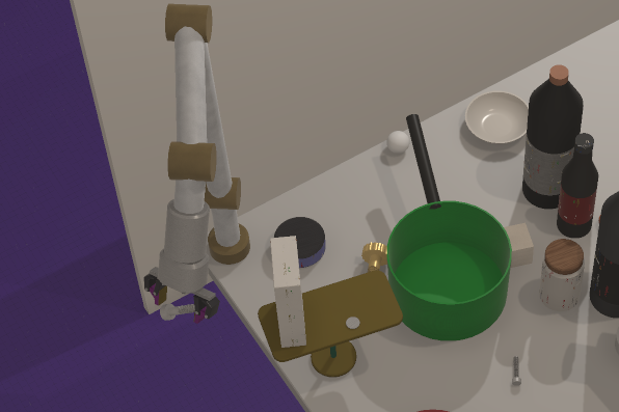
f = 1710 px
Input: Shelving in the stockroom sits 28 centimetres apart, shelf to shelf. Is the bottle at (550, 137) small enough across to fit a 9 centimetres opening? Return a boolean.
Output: true
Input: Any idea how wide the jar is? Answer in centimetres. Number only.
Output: 7
